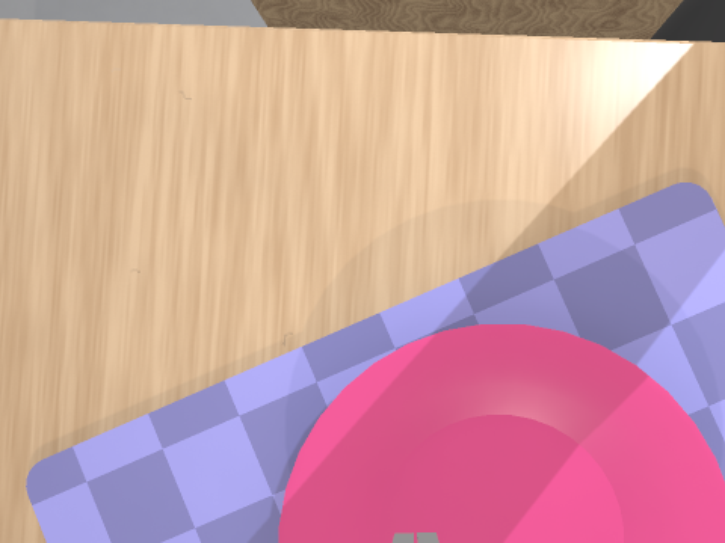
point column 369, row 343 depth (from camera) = 25.5 centimeters
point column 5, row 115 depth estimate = 28.1 centimeters
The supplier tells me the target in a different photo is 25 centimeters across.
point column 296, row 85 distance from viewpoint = 26.5 centimeters
